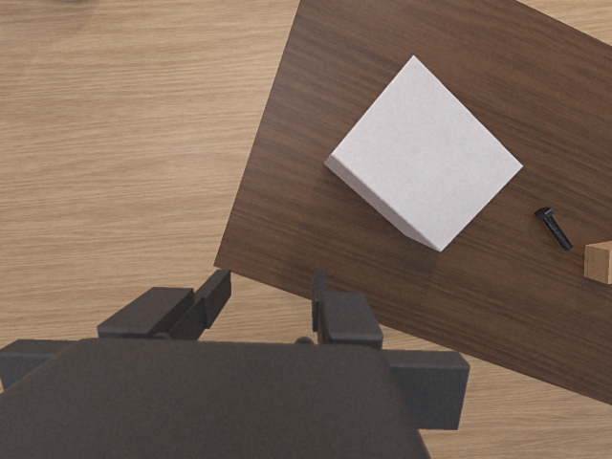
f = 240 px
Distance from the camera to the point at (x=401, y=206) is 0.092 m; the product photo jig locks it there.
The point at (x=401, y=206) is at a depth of 0.092 m.
